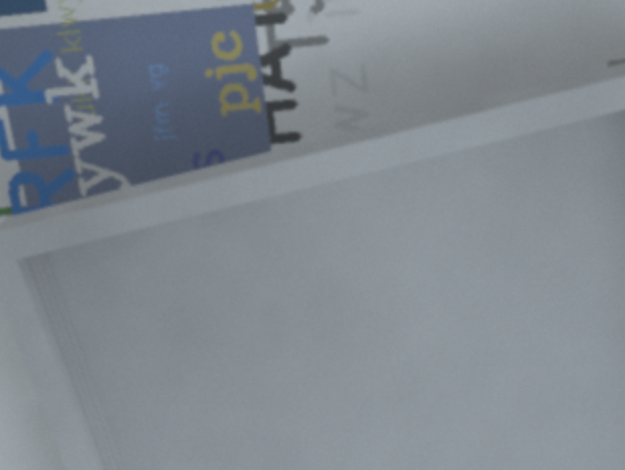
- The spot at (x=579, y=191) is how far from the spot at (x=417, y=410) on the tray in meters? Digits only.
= 0.06
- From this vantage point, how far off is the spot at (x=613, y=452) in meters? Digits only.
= 0.19
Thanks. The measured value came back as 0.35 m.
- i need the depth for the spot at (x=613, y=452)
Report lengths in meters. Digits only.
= 0.35
